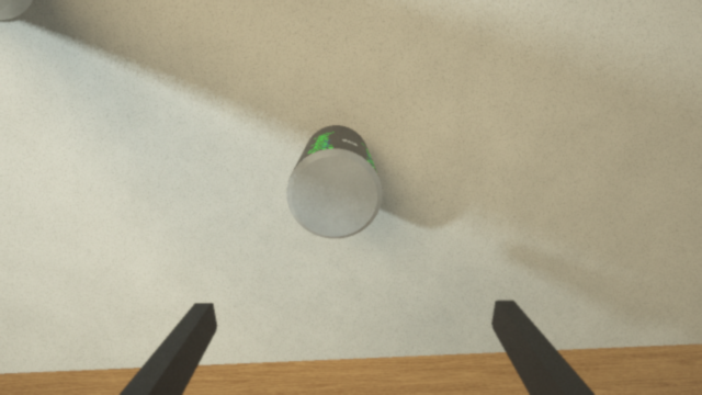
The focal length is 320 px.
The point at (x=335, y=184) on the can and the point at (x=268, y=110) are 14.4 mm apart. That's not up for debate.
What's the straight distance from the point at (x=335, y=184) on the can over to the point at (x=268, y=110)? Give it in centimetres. About 14.4 cm, going by the photo. Is 14.4 mm a typo?
